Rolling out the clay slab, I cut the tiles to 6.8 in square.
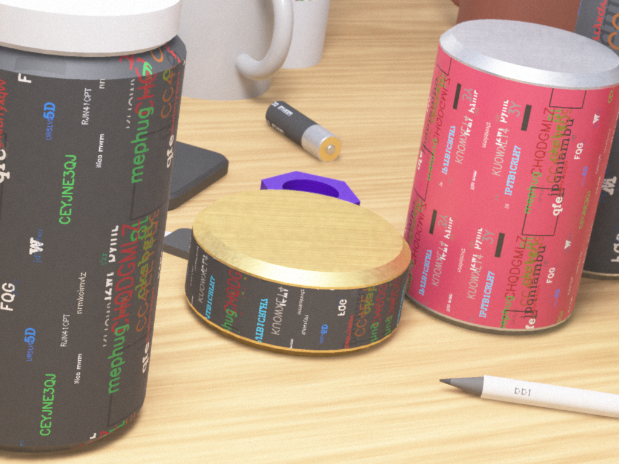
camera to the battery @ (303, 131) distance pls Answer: 31.3 in
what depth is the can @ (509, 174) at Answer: 24 in
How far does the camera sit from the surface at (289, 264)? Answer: 23.2 in
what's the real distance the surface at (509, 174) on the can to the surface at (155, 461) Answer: 7.2 in
